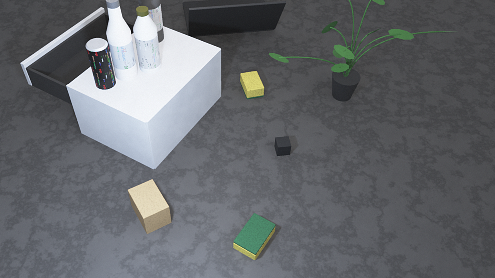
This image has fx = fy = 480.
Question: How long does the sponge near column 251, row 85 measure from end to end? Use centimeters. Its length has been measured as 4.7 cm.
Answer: 4.7 cm.

